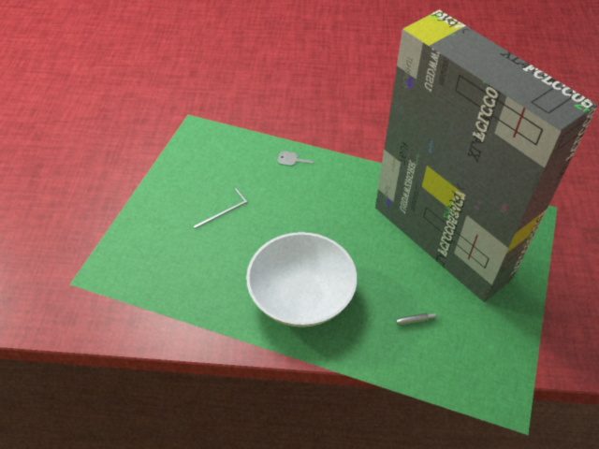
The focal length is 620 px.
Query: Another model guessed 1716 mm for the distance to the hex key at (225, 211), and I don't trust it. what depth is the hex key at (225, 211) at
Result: The depth is 852 mm.
